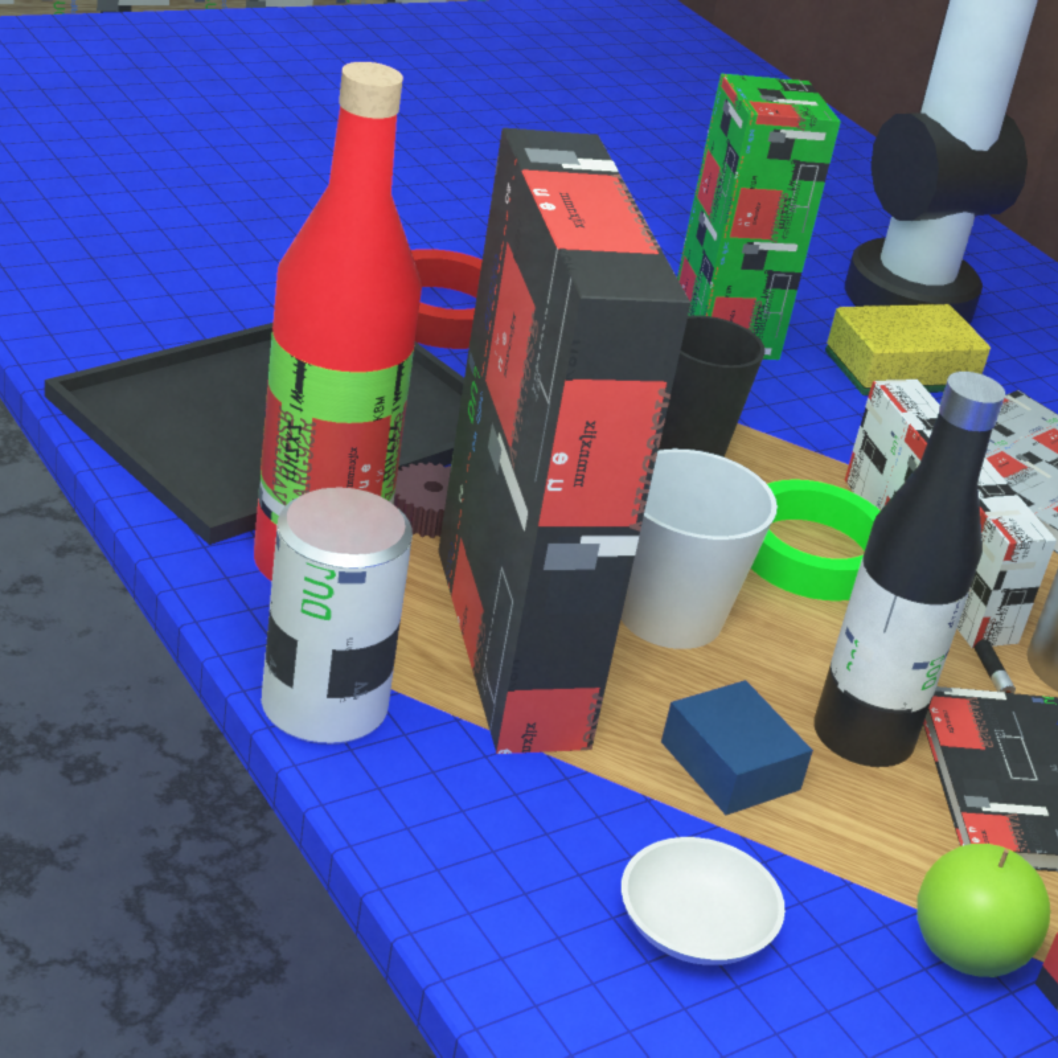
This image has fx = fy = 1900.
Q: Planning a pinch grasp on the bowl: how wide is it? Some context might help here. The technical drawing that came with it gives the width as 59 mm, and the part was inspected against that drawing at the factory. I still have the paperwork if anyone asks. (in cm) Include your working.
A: Physical size = 5.9 cm (as stated)
There's nothing to calculate: the width is 5.9 cm.
